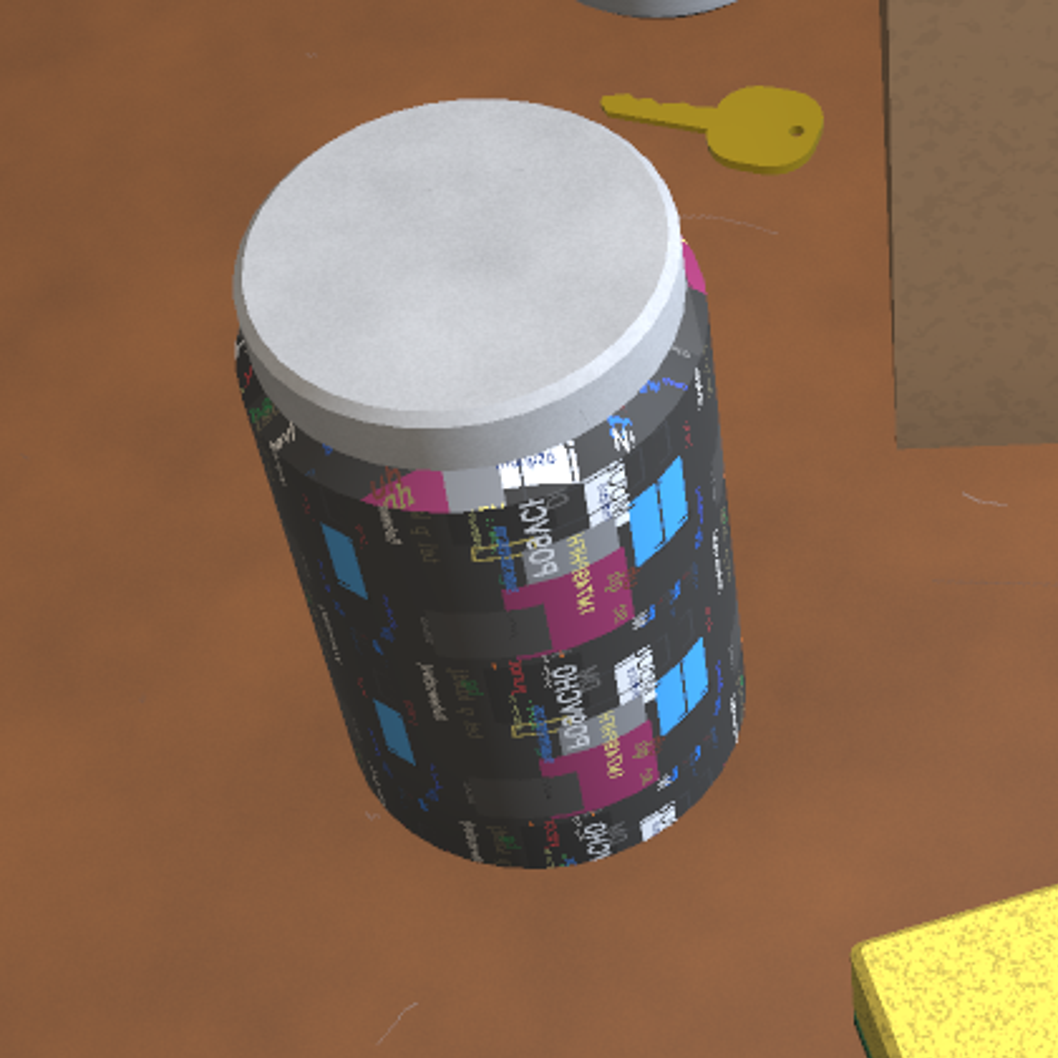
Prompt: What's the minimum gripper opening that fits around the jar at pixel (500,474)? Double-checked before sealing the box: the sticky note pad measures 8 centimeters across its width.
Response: 8.2 centimeters

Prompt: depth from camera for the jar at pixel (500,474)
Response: 45 centimeters

